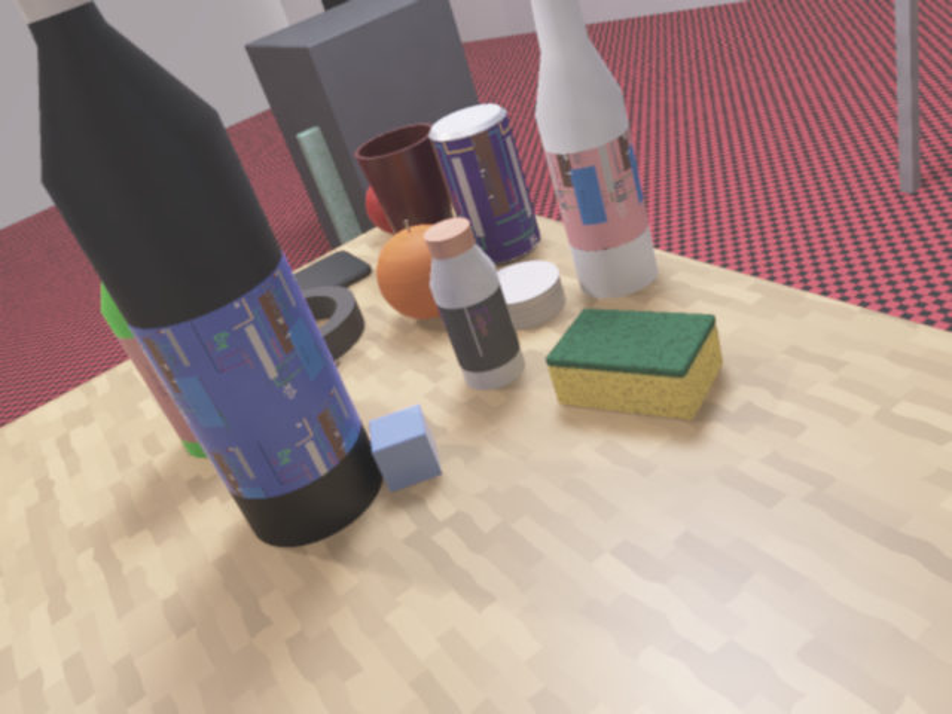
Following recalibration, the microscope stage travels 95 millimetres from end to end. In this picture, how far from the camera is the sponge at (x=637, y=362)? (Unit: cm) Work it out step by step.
Real size ~ 10.4 cm
Endpoints: (545, 359), (720, 367)
Apparent size = sqrt((720 - 545)**2 + (367 - 359)**2) = 175 px
Focal length ~ 820 px
Distance = focal length * real size / apparent size = 820 * 10.4 / 175 = 48.7 cm
